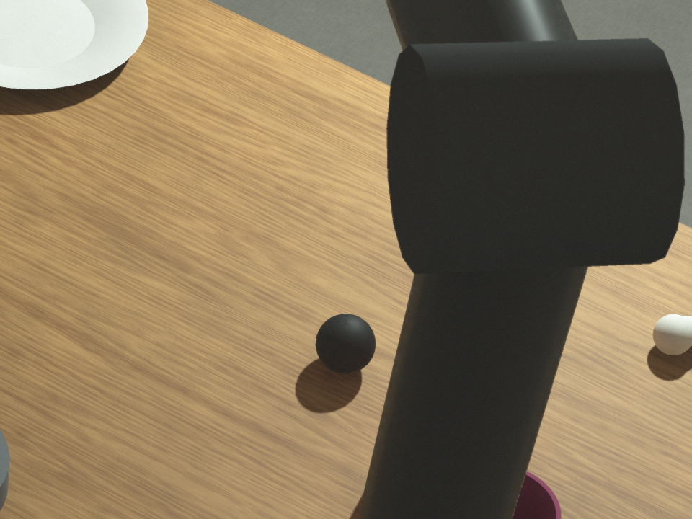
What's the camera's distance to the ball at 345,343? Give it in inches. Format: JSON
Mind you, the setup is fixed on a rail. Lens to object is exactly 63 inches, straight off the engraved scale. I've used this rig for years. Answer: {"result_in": 63}
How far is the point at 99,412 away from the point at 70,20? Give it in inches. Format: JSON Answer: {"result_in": 13}
